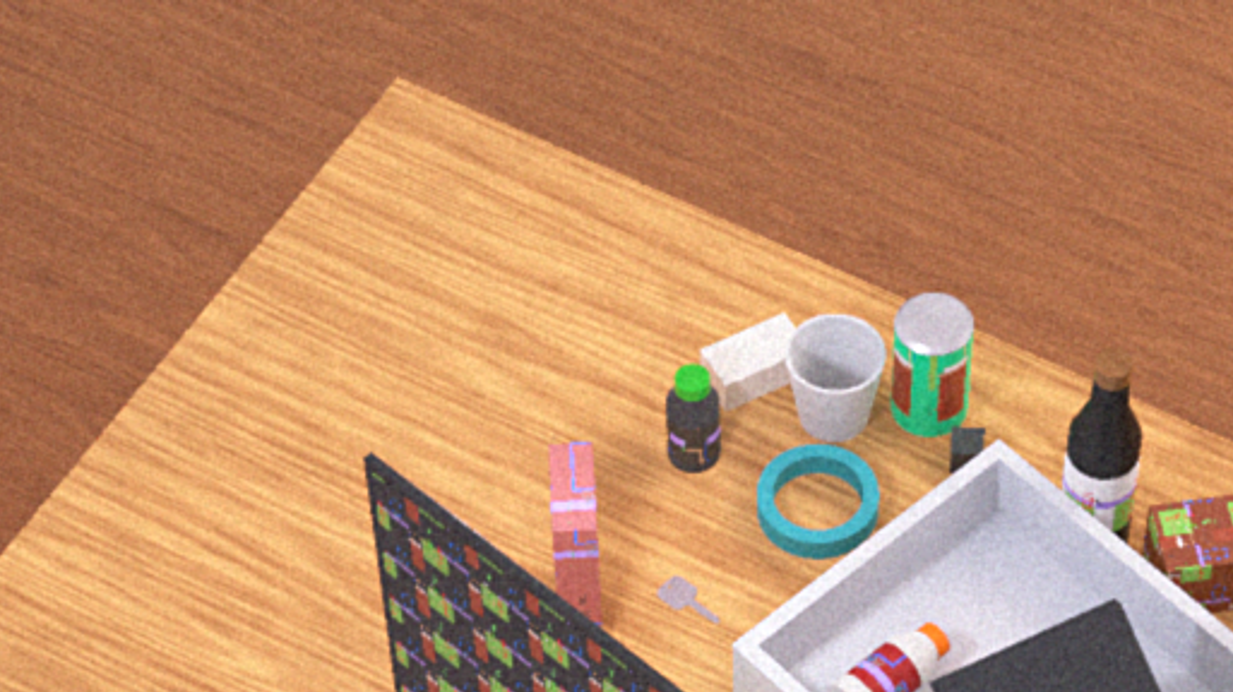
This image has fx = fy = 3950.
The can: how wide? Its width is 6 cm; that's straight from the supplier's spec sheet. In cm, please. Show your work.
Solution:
Real size: about 6.0 cm, as given
So the width is 6.0 cm.
